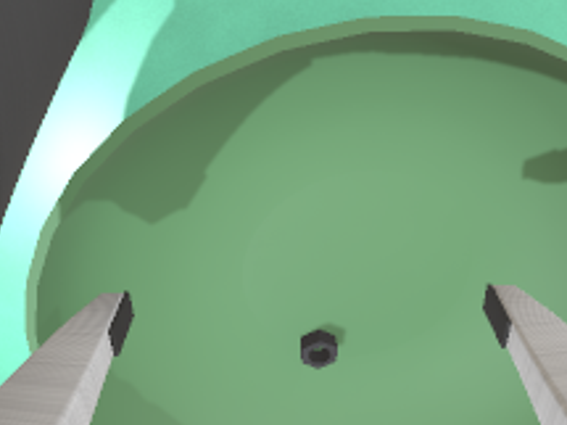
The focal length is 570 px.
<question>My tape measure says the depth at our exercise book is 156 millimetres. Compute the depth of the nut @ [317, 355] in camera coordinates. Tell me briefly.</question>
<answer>That's 210 millimetres.</answer>
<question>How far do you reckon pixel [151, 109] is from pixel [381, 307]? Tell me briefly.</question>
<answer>roughly 124 millimetres</answer>
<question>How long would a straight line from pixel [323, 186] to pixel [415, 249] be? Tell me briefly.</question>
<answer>Looks like 41 millimetres.</answer>
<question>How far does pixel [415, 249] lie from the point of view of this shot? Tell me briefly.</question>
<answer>It's roughly 189 millimetres from the lens.</answer>
